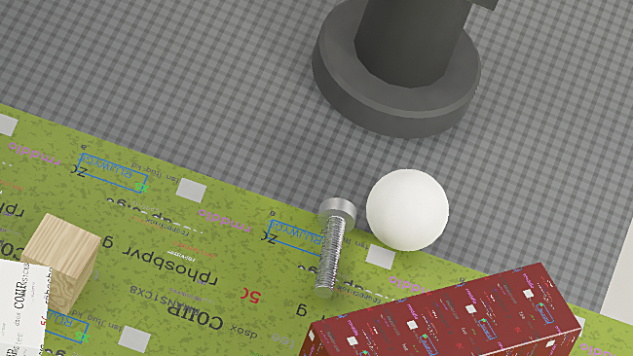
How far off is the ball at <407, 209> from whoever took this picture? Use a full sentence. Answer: The depth of the ball at <407, 209> is 2.26m.
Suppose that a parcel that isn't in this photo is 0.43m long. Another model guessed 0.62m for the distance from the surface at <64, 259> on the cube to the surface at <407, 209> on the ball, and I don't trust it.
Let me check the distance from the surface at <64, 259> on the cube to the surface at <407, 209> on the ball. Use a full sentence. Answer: The 3D distance between the surface at <64, 259> on the cube and the surface at <407, 209> on the ball comes to 0.29m.
